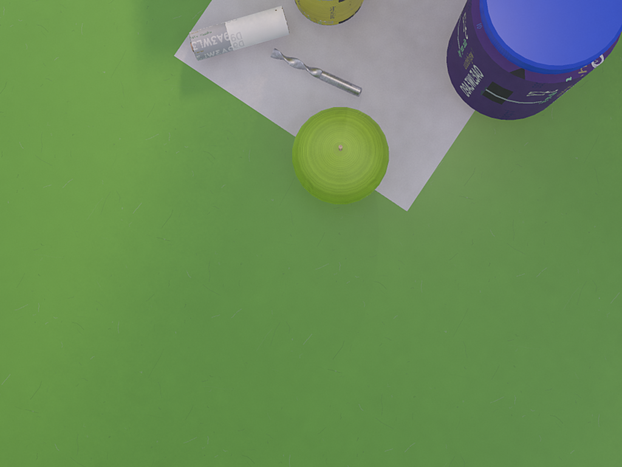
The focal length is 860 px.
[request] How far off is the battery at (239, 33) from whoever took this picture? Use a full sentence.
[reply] Along the camera's viewing axis, the battery at (239, 33) is 61.6 centimetres out.
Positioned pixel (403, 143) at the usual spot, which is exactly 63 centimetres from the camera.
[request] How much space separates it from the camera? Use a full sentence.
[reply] The distance from the camera to pixel (403, 143) is 63 centimetres.
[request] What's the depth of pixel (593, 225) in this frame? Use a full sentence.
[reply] Along the camera's viewing axis, pixel (593, 225) is 62.3 centimetres out.
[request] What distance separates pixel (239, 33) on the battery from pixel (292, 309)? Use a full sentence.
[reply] Measured point to point, pixel (239, 33) on the battery and pixel (292, 309) are 20.2 centimetres apart.
